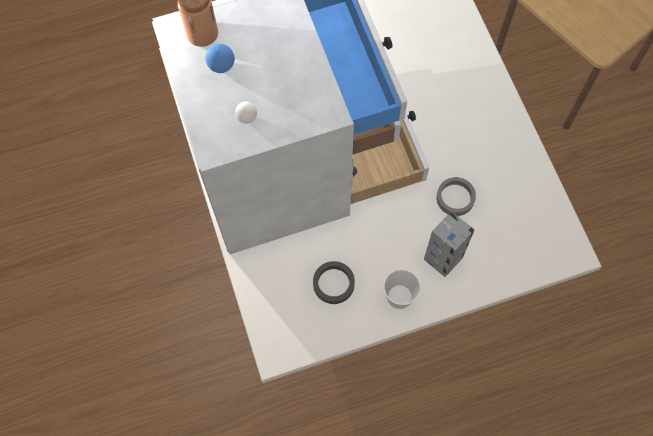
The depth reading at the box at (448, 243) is 1.9 meters.
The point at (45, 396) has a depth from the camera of 2.9 meters.
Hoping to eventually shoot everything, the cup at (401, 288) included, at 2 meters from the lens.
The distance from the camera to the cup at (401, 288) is 2.1 meters.
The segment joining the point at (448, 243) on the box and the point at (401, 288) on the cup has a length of 0.2 meters.
